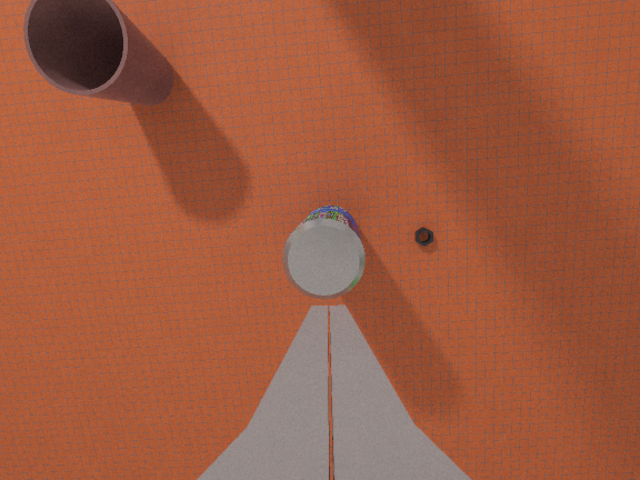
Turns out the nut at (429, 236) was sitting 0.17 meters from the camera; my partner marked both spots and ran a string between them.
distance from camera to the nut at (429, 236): 0.17 meters
